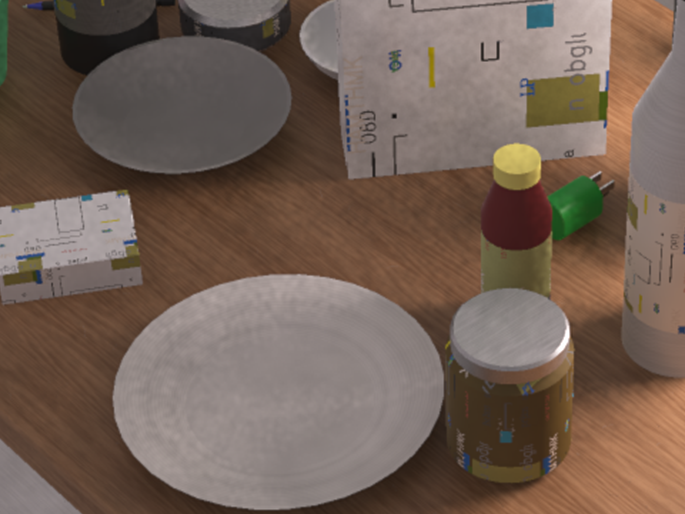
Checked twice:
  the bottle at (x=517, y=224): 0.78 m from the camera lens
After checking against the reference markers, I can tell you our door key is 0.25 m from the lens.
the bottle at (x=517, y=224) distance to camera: 0.78 m
